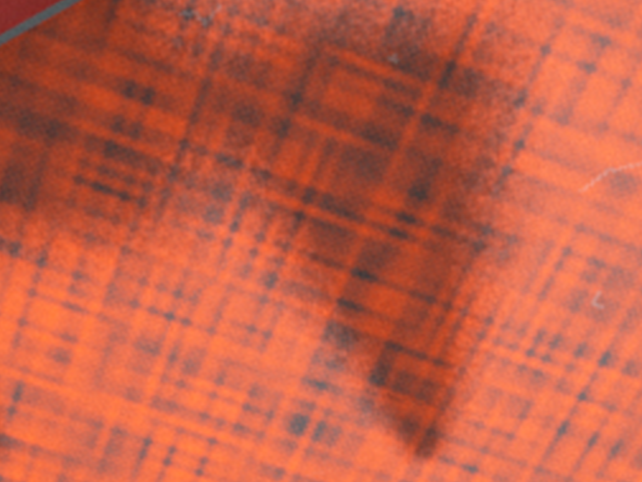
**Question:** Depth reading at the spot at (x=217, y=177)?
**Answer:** 14.9 cm

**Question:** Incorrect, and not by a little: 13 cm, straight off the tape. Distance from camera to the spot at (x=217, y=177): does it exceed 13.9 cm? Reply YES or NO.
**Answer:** NO

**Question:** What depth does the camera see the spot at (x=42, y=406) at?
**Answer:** 14.4 cm

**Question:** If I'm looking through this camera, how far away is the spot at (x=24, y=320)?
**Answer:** 13.8 cm

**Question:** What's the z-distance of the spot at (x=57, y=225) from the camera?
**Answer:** 13.3 cm

